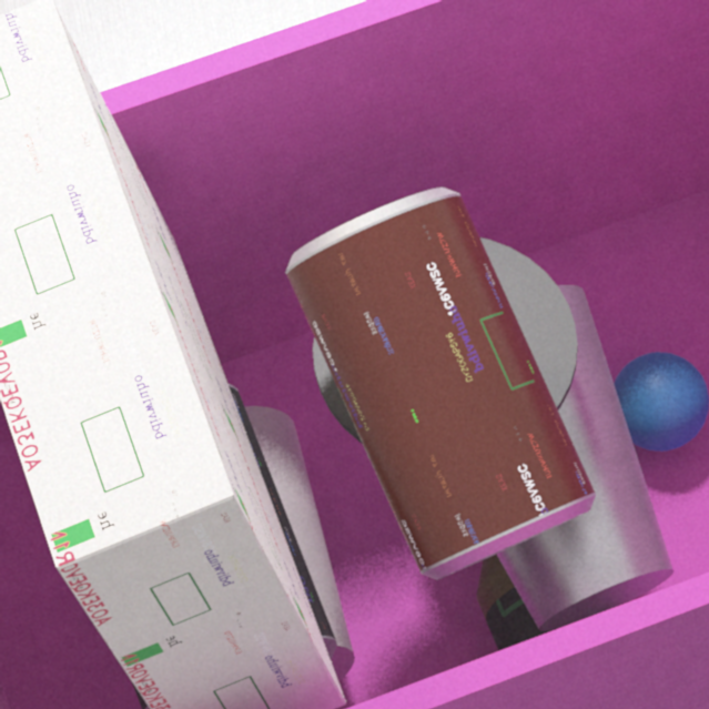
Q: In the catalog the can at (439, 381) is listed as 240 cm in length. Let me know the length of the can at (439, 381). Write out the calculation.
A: 240 cm can't be right, so I'll go by the picture.
Distance ≈ 117.7 cm
Opposite edges: (364, 214), (513, 545)
Apparent size = sqrt((513 - 364)^2 + (545 - 214)^2) = 363 px
Focal length ≈ 3500 px
Actual size = distance * apparent size / focal length = 117.7 * 363 / 3500 = 12.2 cm
